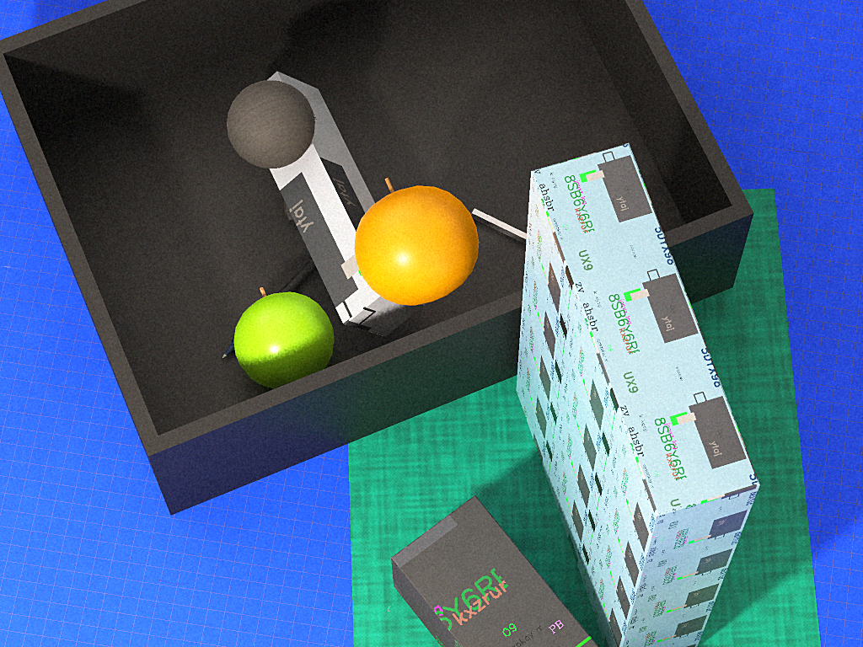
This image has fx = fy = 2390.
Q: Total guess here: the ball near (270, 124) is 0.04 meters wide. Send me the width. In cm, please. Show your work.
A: Depth ~ 152.4 cm
Edges: (227, 124), (314, 124)
Size in the image = 314 - 227 = 87 px
Actual size = depth * size in the image / focal length = 152.4 * 87 / 2390 = 5.5 cm
